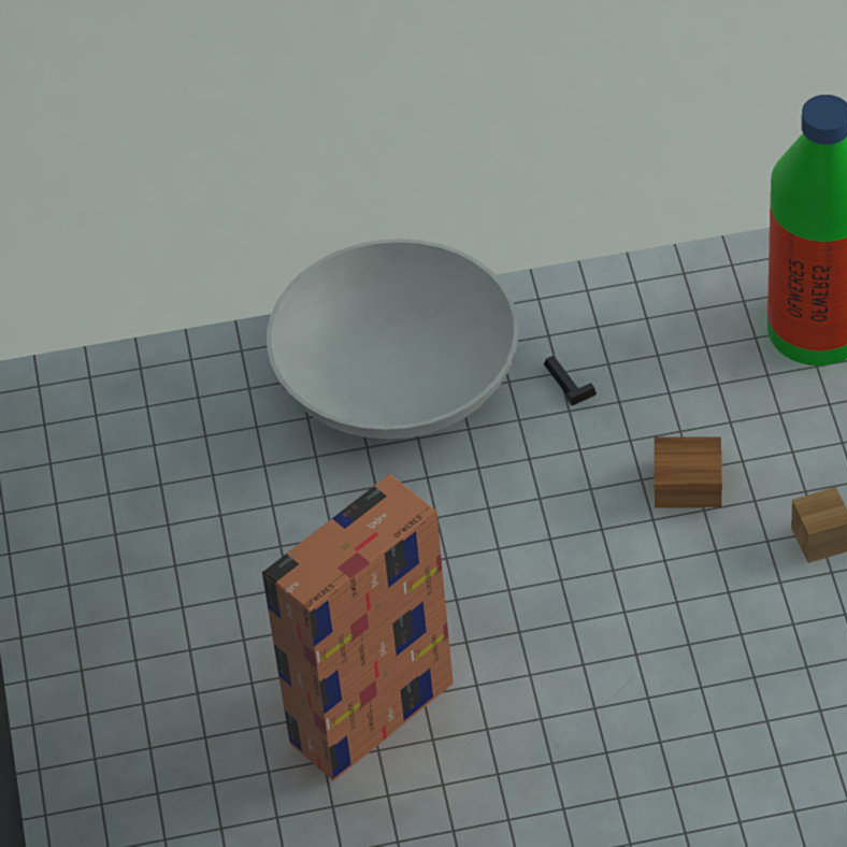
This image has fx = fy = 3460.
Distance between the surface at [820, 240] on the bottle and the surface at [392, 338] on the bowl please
0.3m.
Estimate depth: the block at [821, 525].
2.11m.
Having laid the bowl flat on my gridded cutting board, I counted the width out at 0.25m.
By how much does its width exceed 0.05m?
0.2m.
